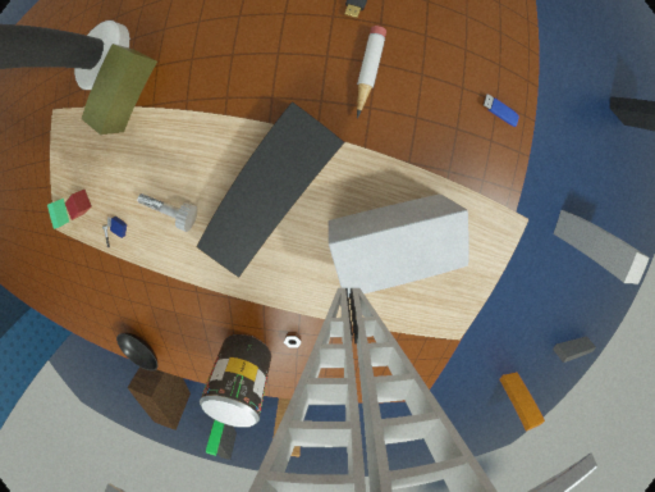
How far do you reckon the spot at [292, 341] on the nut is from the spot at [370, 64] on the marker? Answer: About 328 millimeters.
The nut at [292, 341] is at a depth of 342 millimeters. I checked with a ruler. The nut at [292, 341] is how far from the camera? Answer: 342 millimeters.
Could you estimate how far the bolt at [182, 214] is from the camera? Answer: About 233 millimeters.
